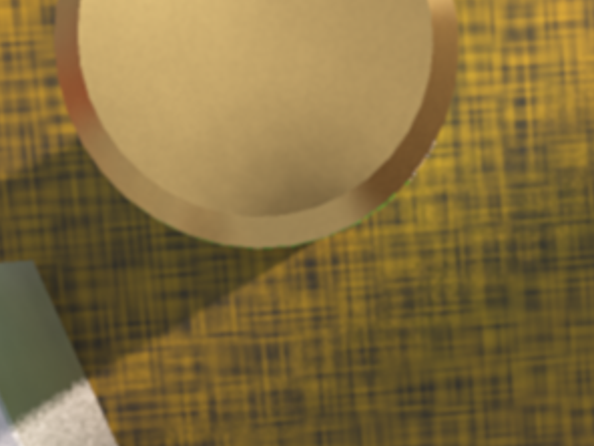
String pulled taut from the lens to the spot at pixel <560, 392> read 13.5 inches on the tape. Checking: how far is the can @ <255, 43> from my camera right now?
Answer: 6.5 inches
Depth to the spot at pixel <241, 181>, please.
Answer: 6.5 inches
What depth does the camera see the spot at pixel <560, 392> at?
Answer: 13.5 inches
